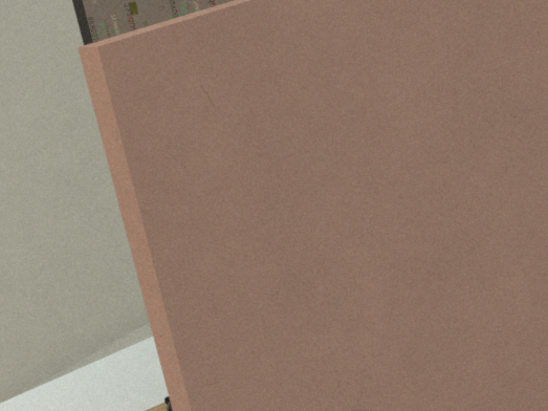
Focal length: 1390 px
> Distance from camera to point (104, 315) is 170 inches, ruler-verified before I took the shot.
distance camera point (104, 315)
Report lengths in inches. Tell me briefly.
The depth of point (104, 315) is 170 inches.
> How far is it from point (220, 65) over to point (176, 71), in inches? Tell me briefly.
In the real scene, point (220, 65) and point (176, 71) are separated by 1 inch, point to point.
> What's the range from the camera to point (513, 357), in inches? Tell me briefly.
The z-distance from the camera to point (513, 357) is 32.2 inches.
